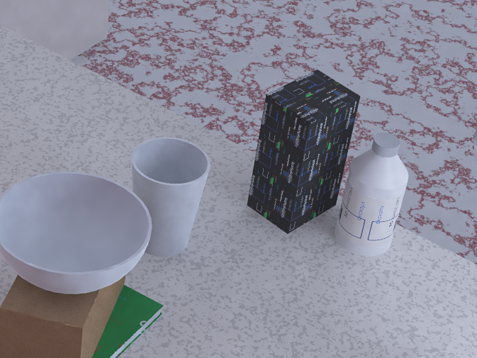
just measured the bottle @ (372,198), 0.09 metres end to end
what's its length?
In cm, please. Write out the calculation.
Physical size = 9.0 cm (from the question)
There's nothing to calculate: the length is 9.0 cm.
